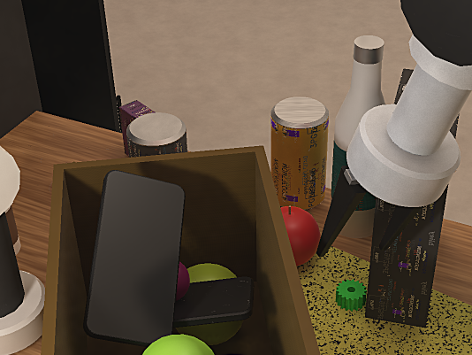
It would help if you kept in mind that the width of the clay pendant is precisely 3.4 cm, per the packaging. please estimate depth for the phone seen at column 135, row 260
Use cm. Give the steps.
True size ≈ 7.5 cm
Edge pixels: (93, 253), (178, 265)
Size in the image = √((178 - 93)² + (265 - 253)²) = 86 px
Focal length ≈ 870 px
Distance = focal length × true size / size in the image = 870 × 7.5 / 86 = 75.9 cm
